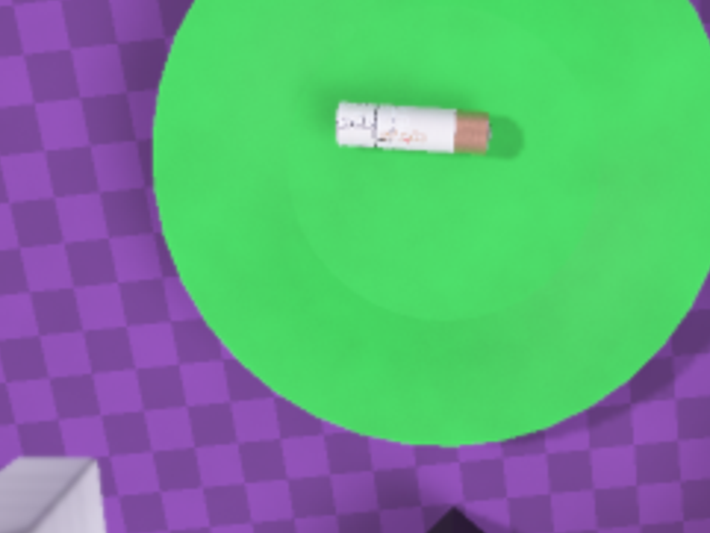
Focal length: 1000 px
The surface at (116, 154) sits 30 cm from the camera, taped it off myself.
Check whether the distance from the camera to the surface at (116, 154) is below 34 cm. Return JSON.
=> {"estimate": true}
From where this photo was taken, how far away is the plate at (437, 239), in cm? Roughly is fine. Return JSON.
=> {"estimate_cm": 29}
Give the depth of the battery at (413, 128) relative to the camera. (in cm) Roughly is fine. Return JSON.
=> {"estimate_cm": 27}
